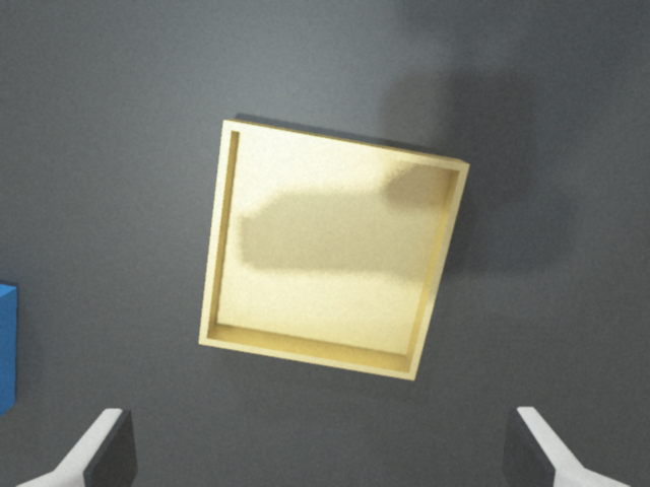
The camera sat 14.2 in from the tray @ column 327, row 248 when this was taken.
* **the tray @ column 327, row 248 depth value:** 14.2 in
